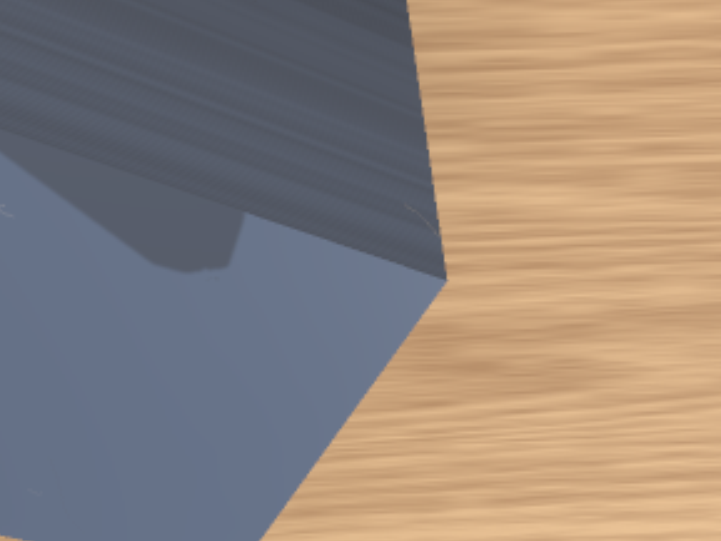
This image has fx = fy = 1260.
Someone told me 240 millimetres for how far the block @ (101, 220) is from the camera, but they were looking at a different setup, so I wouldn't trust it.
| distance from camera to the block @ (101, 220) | 114 millimetres |
